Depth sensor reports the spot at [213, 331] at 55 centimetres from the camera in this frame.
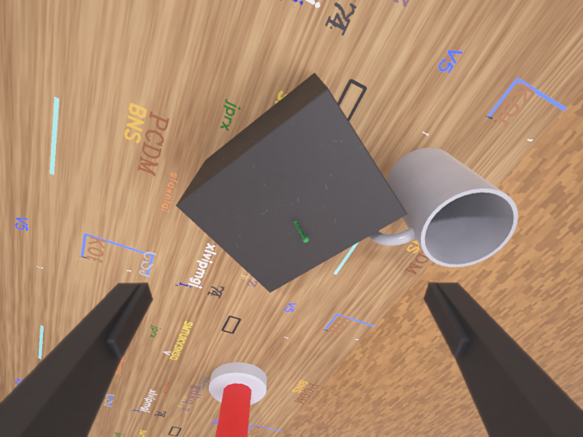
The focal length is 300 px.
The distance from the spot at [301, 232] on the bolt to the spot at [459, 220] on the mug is 21 centimetres.
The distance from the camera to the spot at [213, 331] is 55 centimetres.
